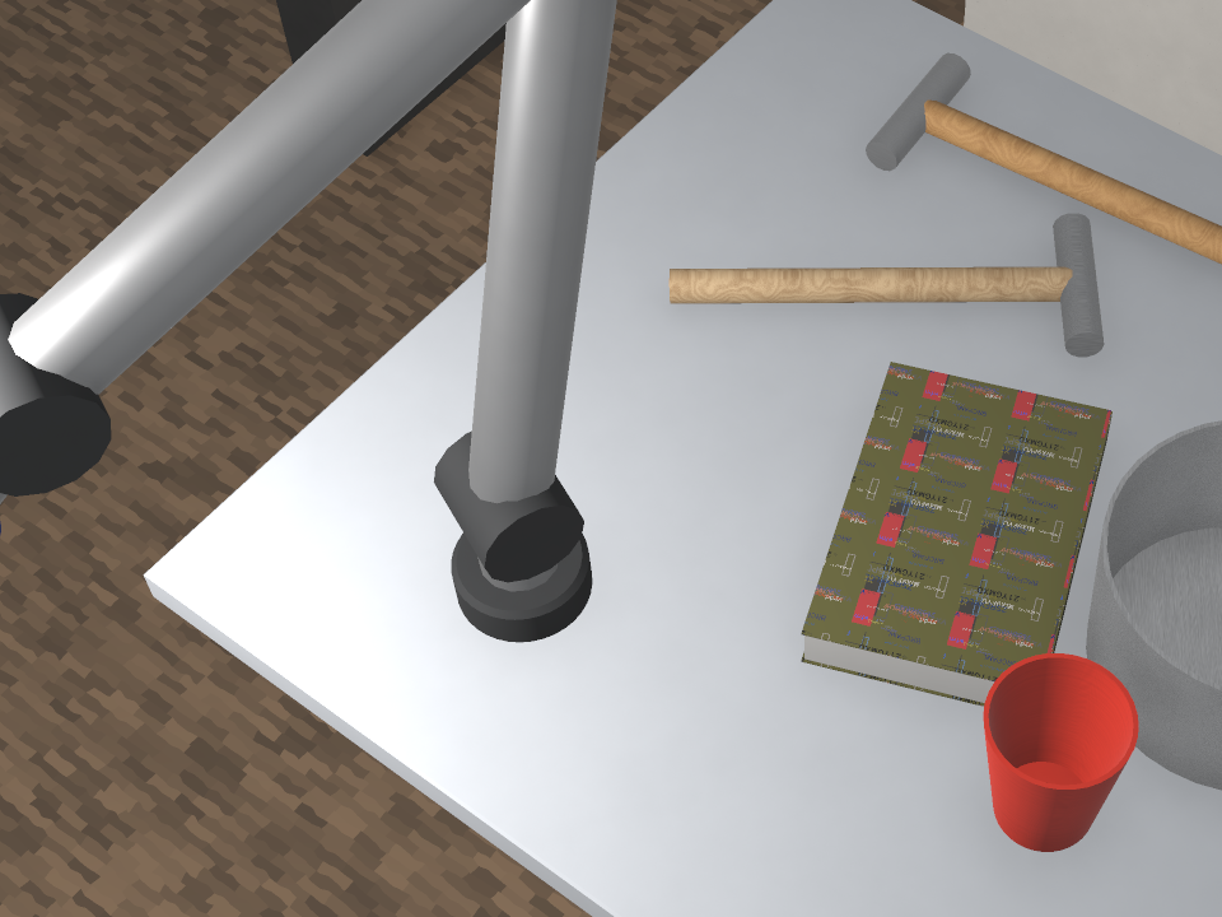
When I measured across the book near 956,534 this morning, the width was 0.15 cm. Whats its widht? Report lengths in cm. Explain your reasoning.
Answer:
0.15 cm can't be right, so I'll go by the picture.
Depth ≈ 136.6 cm
Edges: (843, 507), (1075, 565)
Apparent span = √((1075 − 843)² + (565 − 507)²) = 239 px
Focal length ≈ 2160 px
Physical span = depth × apparent span / focal length = 136.6 × 239 / 2160 = 15.1 cm
